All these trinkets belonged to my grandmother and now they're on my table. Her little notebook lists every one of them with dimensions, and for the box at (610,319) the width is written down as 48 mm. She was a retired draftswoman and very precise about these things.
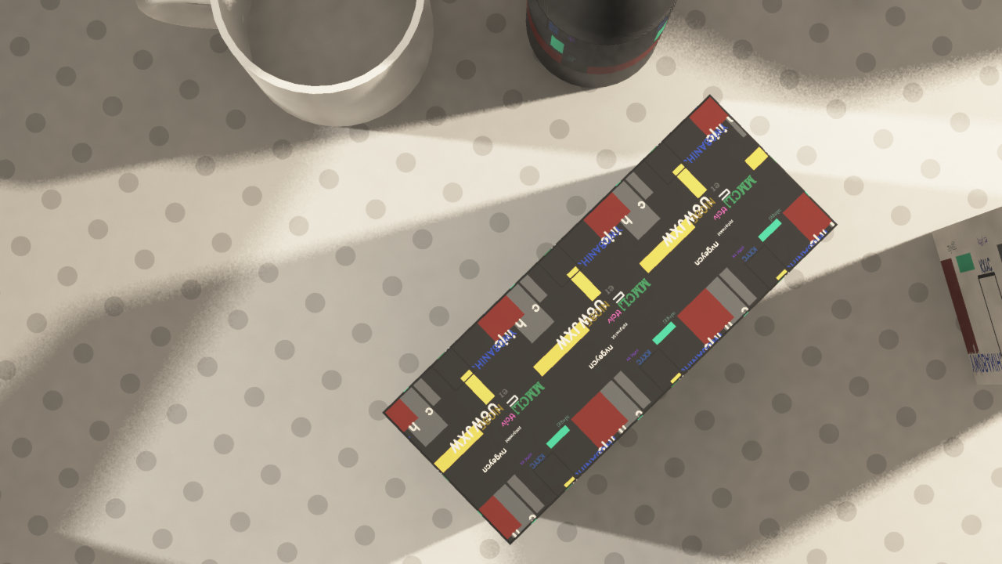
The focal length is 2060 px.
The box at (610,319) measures 48 mm across.
